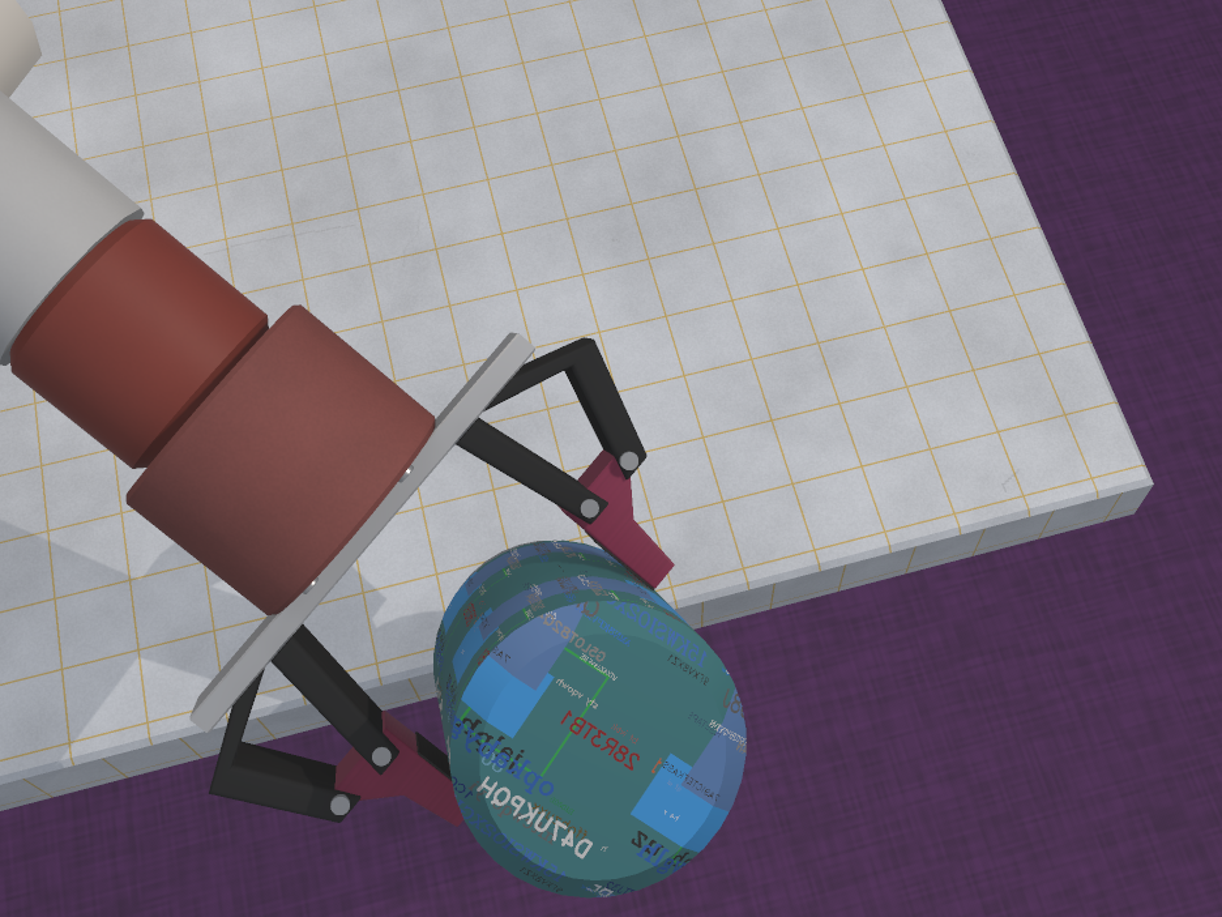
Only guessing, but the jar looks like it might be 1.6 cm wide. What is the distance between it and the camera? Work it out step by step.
Physical span ≈ 6.4 cm
Opposite edges: (446, 740), (735, 690)
Span in pixels = √((735 - 446)² + (740 - 690)²) = 293 px
Focal length ≈ 1630 px
Distance = focal length × physical span / span in pixels = 1630 × 6.4 / 293 = 35.6 cm
